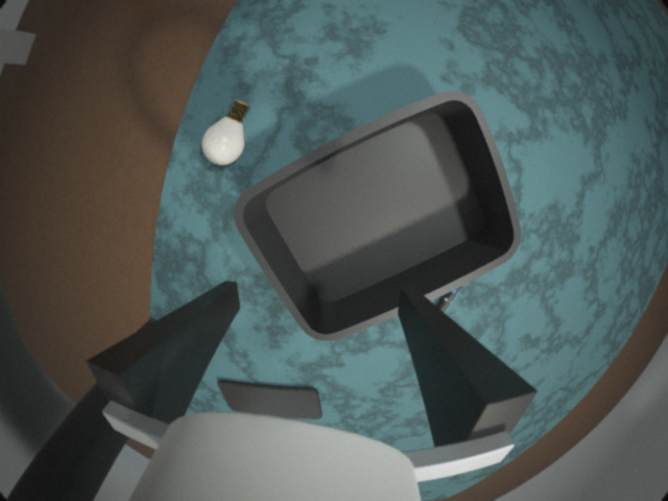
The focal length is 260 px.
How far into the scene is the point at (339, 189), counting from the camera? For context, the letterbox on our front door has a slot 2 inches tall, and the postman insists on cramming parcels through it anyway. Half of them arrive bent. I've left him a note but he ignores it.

Depth: 9 inches.

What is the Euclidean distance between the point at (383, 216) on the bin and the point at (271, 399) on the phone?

Approximately 11 inches.

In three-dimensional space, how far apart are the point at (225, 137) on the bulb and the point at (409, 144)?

6 inches or so.

